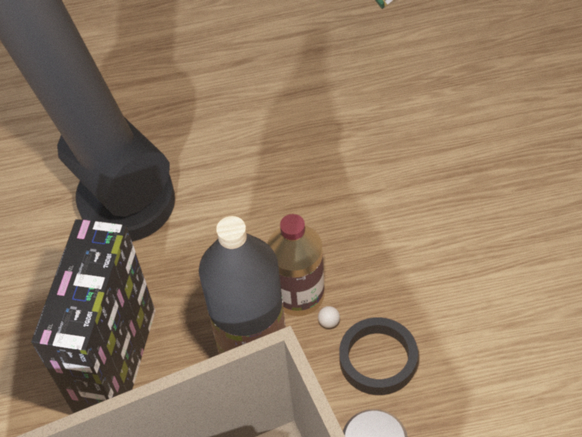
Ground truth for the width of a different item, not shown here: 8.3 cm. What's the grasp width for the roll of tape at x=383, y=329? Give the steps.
Depth ~ 126.6 cm
Endpoints: (339, 353), (416, 359)
Size in the image = sqrt((416 - 339)**2 + (359 - 353)**2) = 77 px
Focal length ~ 1010 px
Real size = depth * size in the image / focal length = 126.6 * 77 / 1010 = 9.7 cm
